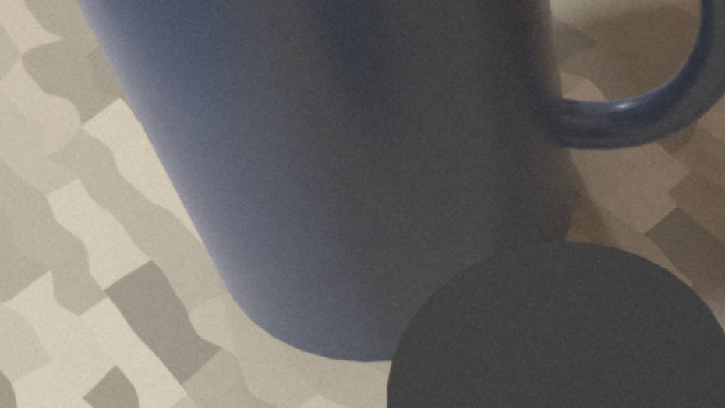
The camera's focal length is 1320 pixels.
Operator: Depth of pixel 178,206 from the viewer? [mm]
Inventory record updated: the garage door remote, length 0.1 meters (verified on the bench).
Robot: 311 mm
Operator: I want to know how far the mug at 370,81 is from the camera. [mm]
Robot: 208 mm
